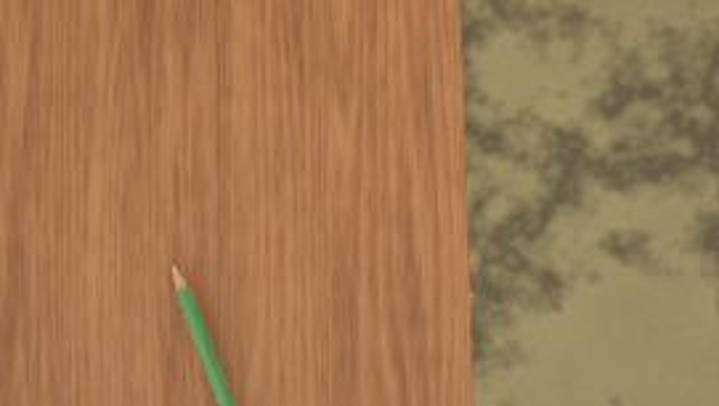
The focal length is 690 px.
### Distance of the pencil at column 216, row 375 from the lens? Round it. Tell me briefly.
Approximately 38 cm.

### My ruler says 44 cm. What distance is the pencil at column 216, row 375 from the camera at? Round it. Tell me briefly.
44 cm from the camera.

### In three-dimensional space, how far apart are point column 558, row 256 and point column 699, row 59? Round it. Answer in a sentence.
I get 14 cm.

